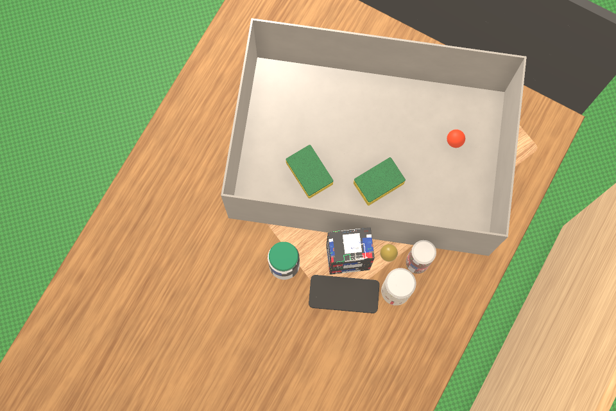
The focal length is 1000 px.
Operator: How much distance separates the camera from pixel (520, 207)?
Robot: 2.3 meters
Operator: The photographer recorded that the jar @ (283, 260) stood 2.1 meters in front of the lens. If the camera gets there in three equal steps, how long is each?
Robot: 0.7 meters
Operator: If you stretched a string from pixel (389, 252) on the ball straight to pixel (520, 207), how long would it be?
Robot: 0.32 meters
